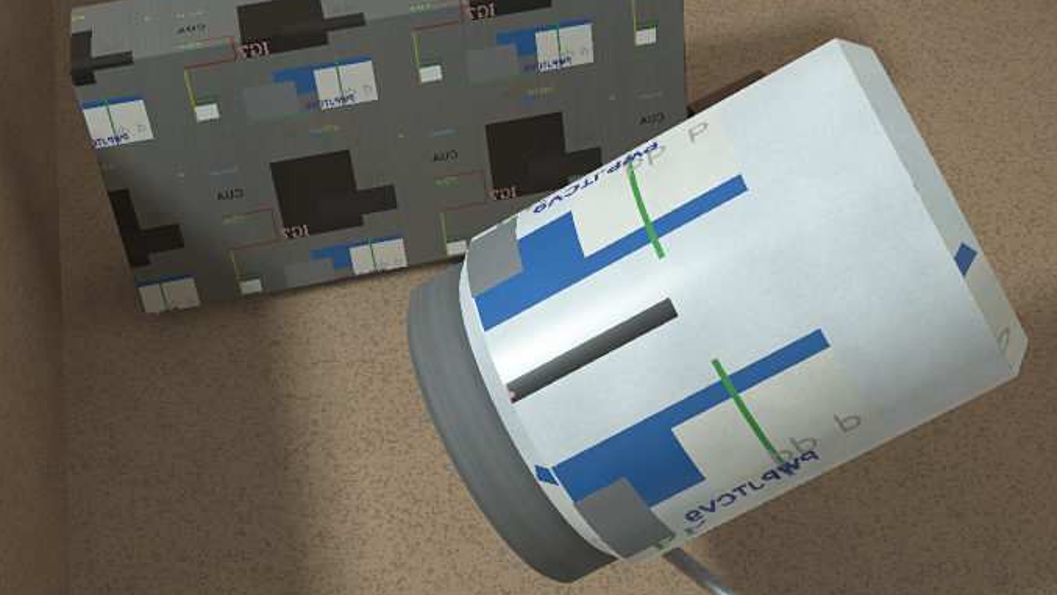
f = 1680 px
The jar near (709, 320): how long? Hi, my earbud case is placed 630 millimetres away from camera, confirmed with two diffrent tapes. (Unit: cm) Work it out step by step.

Distance from the camera: about 36.1 cm
Opposite edges: (451, 461), (949, 194)
Apparent size = sqrt((949 - 451)^2 + (461 - 194)^2) = 565 px
Physical size = distance from the camera * apparent size / focal length = 36.1 * 565 / 1680 = 12.1 cm
